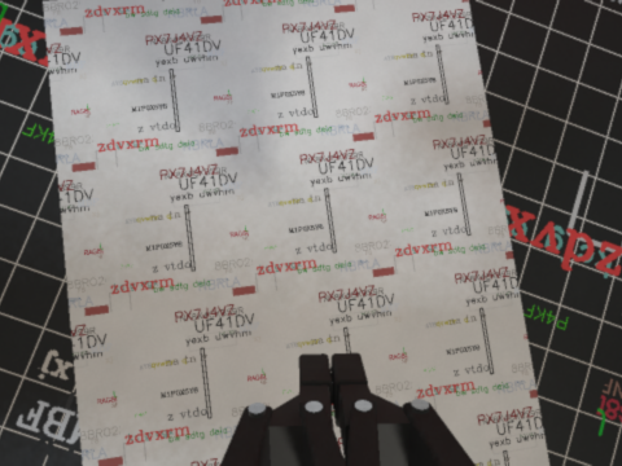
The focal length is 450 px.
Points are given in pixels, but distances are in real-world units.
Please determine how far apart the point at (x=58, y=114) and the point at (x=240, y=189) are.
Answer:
9.2 cm.
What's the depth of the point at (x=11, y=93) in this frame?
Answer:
20.8 cm.
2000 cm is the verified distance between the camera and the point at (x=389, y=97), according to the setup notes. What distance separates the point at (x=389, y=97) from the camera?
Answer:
About 22.7 cm, going by the photo. Is 2000 cm a typo?
